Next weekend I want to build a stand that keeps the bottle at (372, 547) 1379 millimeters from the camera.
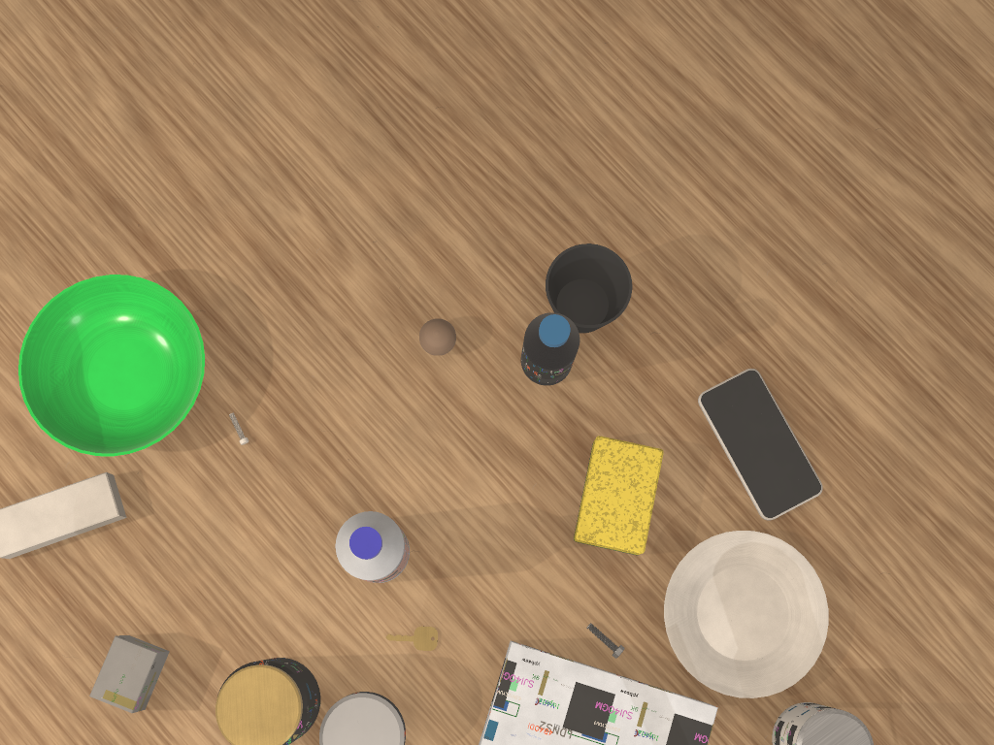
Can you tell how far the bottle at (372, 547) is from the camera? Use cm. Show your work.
Physical span ≈ 7.4 cm
Opposite edges: (345, 521), (398, 574)
Span in pixels = √((398 - 345)² + (574 - 521)²) = 75 px
Focal length ≈ 1290 px
Depth = focal length · physical span / span in pixels = 1290 · 7.4 / 75 = 127.3 cm
